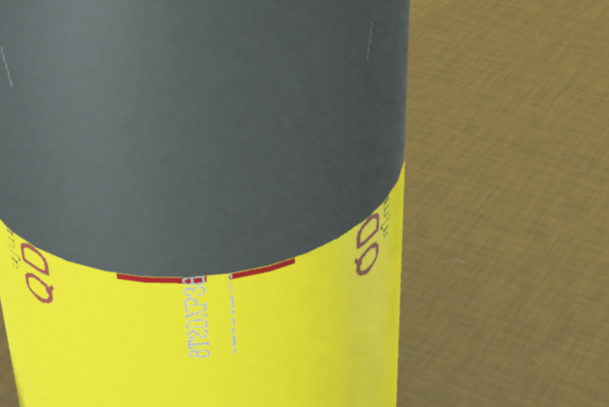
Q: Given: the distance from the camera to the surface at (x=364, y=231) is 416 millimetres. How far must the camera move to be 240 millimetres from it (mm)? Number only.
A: 176
